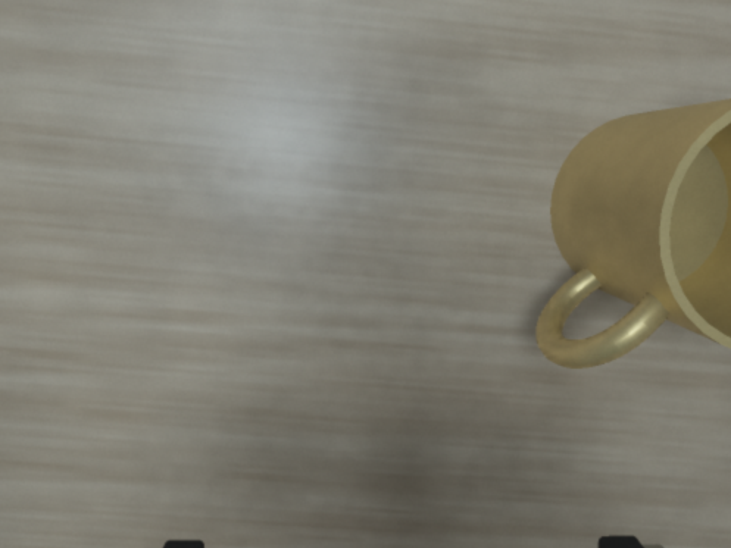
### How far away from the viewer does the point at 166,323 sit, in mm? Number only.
320

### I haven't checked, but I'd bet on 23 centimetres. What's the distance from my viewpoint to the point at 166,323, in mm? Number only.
320

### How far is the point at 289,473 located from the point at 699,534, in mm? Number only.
194

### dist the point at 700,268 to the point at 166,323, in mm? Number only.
231

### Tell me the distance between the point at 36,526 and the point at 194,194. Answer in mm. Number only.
164

